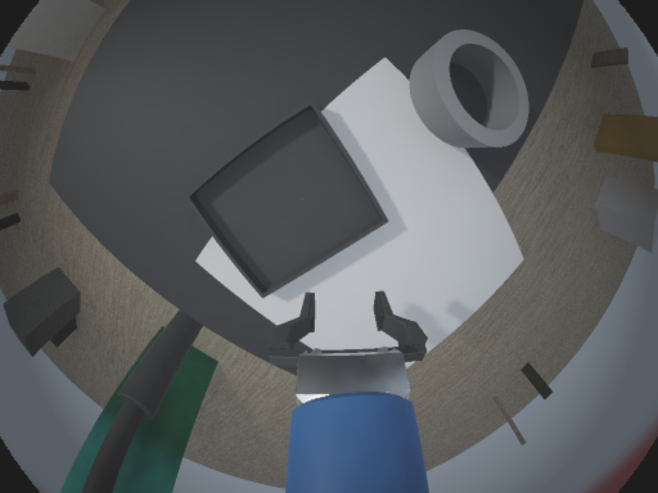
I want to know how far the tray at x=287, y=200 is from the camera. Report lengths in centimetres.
19.4 centimetres.

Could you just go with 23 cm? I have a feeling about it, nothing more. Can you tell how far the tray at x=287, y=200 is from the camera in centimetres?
19.4 centimetres.

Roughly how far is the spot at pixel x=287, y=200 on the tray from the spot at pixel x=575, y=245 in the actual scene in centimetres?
240.7 centimetres.

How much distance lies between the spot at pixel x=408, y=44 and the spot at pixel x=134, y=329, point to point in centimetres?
204.3 centimetres.

